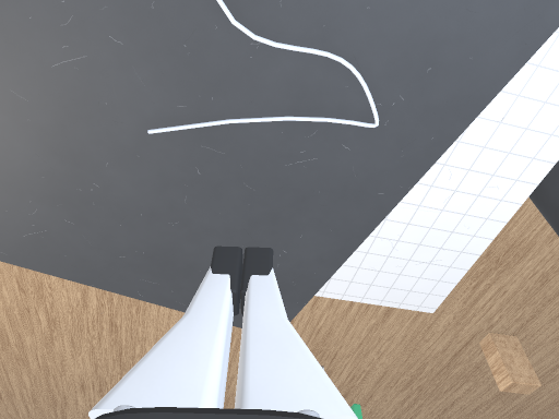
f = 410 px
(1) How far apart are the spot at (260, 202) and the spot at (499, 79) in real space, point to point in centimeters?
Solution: roughly 23 cm
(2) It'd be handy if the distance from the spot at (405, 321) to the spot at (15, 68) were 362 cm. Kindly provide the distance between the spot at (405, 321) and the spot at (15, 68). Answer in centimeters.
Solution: roughly 200 cm
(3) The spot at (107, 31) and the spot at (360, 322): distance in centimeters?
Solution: roughly 192 cm
